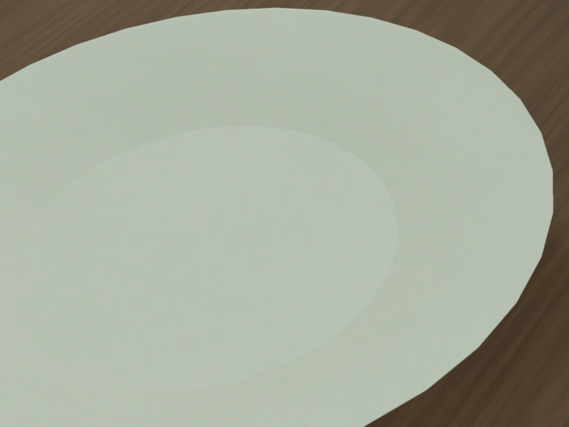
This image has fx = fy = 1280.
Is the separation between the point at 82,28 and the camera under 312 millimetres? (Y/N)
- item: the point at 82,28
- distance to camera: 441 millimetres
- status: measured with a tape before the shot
N
